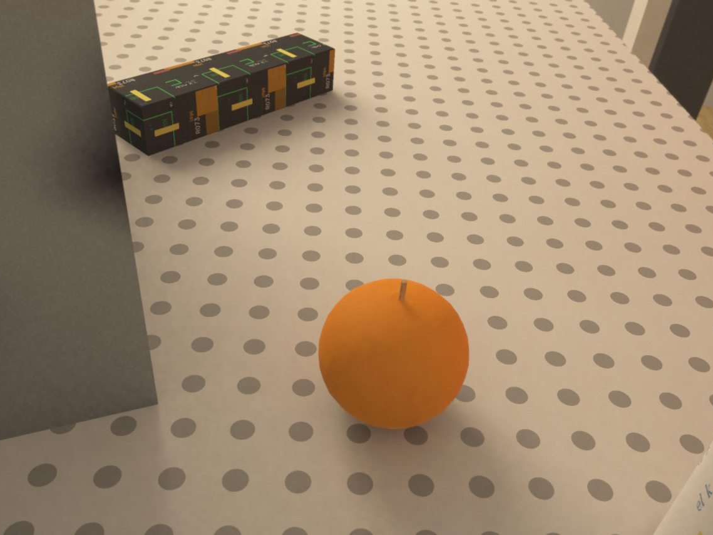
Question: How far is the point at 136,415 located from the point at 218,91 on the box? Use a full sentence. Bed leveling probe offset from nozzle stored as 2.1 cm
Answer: Measured point to point, the point at 218,91 on the box and the point at 136,415 are 27.8 cm apart.

